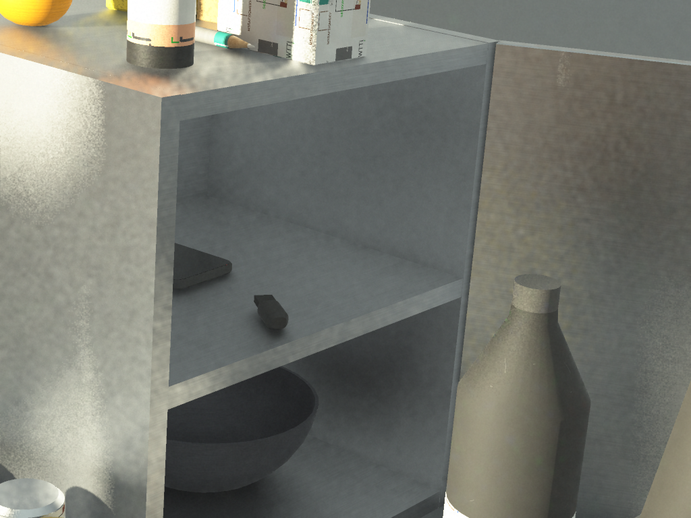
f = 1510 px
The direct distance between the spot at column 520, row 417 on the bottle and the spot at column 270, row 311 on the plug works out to 239 mm.
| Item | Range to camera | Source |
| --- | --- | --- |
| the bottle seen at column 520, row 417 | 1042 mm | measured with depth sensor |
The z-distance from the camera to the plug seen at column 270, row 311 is 1218 mm.
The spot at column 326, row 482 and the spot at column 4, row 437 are 356 mm apart.
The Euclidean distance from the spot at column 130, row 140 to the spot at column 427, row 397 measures 501 mm.
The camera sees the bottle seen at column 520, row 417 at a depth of 1042 mm.
